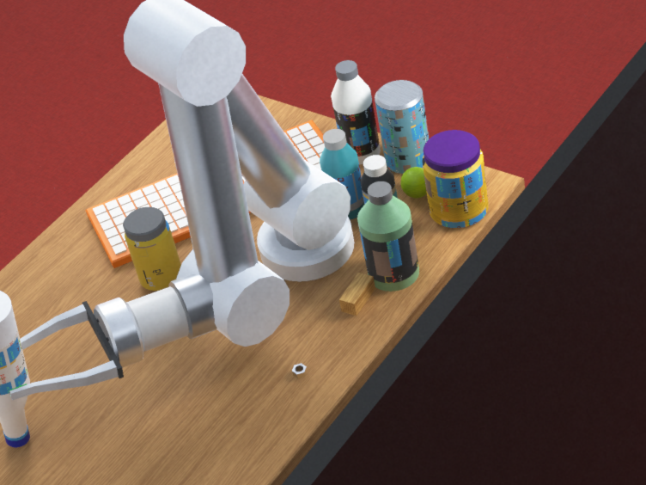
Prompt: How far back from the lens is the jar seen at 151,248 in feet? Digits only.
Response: 6

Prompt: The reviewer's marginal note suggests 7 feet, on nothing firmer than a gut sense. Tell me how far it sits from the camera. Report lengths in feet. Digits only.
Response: 6

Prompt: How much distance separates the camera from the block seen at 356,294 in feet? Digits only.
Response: 6

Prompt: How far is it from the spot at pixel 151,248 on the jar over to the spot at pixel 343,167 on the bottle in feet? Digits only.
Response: 1

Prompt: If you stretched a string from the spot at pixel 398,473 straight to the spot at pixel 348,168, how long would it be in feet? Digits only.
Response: 3

